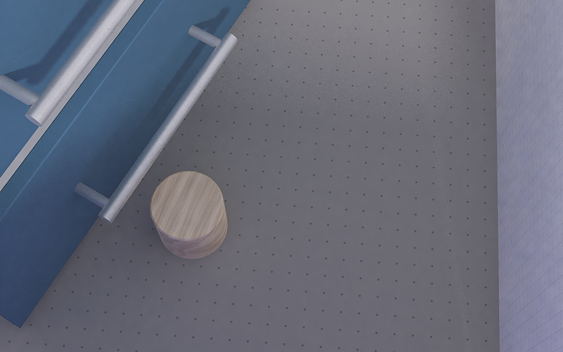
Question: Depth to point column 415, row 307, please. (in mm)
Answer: 676 mm

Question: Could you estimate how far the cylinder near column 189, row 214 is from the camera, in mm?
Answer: 648 mm

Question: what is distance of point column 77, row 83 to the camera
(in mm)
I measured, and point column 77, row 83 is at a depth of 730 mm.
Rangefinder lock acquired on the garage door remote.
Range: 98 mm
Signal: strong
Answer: 730 mm

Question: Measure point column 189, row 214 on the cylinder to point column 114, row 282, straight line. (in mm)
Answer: 89 mm

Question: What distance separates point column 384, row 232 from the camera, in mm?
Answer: 696 mm

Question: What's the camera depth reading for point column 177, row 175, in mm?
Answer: 658 mm

